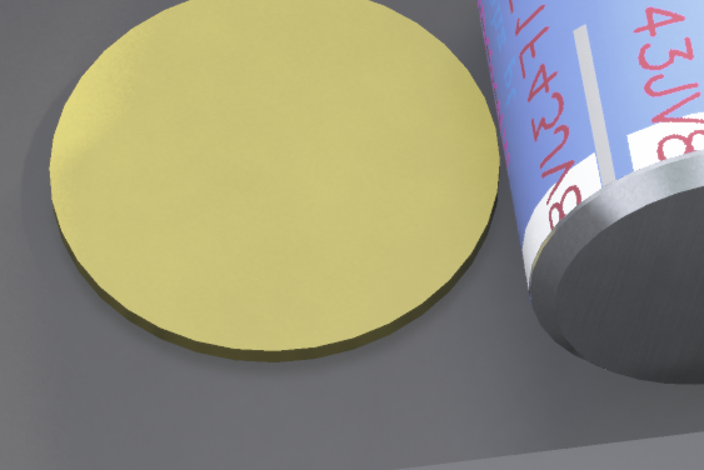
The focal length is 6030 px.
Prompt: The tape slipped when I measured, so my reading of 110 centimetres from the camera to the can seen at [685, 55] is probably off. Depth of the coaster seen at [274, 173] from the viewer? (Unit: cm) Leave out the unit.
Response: 116.6

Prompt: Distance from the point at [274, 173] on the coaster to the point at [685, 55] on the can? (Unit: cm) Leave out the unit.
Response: 10.7

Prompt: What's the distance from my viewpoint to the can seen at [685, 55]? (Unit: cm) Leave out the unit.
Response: 109.3

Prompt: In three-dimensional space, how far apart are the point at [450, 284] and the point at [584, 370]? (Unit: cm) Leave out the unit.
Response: 3.2

